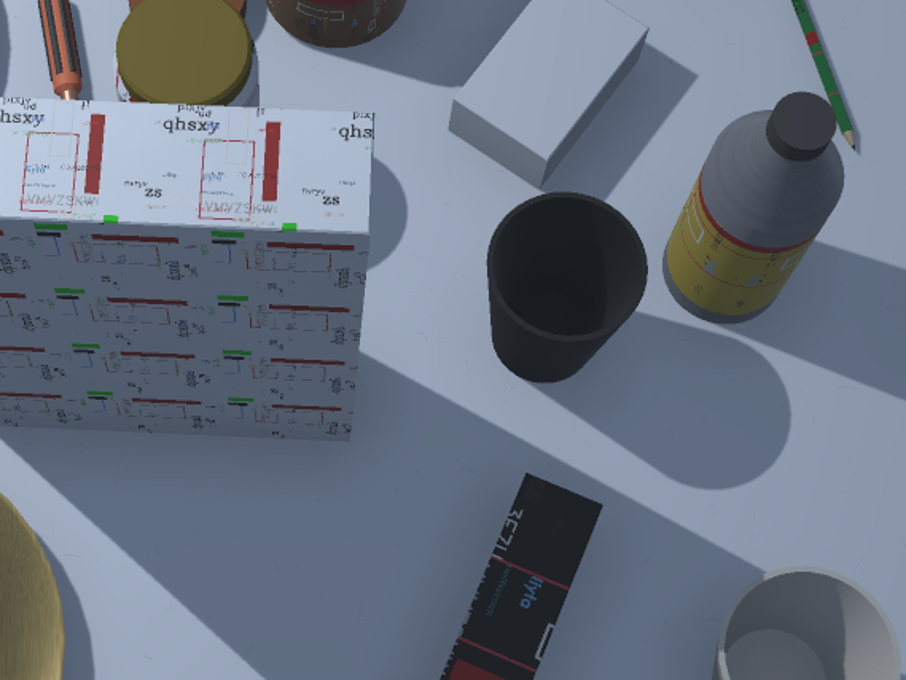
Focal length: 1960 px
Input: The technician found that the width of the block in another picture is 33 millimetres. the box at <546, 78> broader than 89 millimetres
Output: no
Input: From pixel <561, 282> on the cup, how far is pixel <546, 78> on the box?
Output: roughly 113 millimetres
